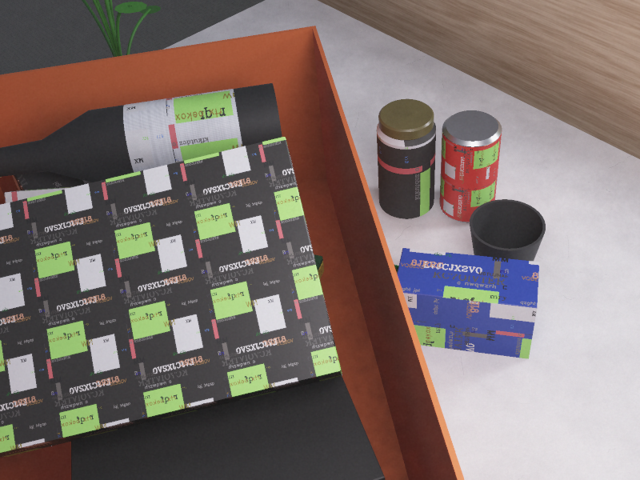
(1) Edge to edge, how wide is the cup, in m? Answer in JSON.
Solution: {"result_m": 0.077}
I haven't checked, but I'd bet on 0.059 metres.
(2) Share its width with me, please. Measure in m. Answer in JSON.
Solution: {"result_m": 0.077}
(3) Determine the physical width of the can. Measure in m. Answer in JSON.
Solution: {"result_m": 0.064}
